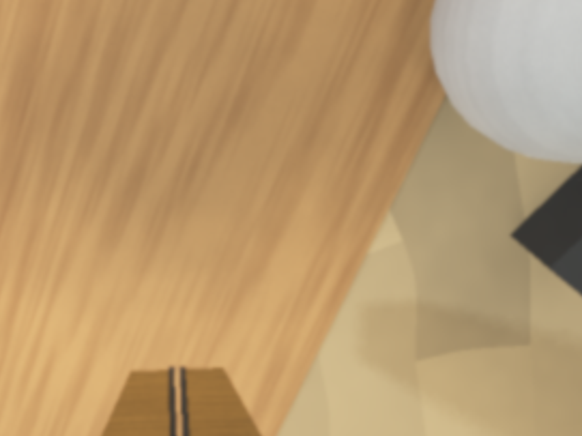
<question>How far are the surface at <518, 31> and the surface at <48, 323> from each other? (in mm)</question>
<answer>139 millimeters</answer>
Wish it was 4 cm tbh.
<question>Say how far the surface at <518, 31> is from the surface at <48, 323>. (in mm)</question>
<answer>139 millimeters</answer>
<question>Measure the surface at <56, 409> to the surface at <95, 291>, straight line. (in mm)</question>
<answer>42 millimeters</answer>
